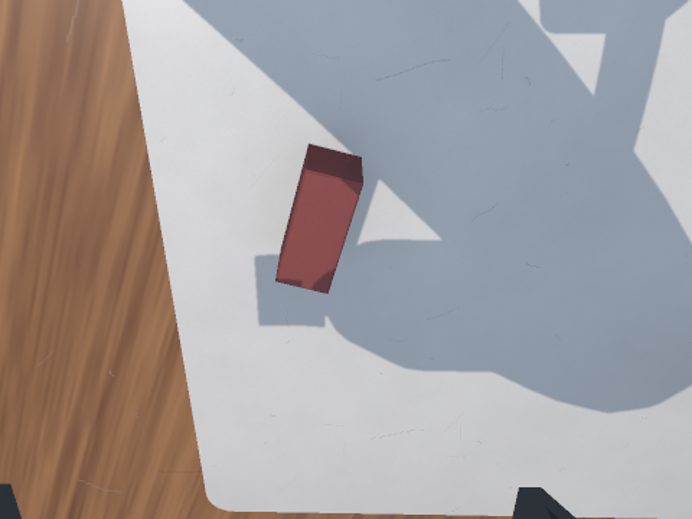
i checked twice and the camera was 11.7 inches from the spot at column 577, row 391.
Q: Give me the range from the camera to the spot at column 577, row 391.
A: 11.7 inches.
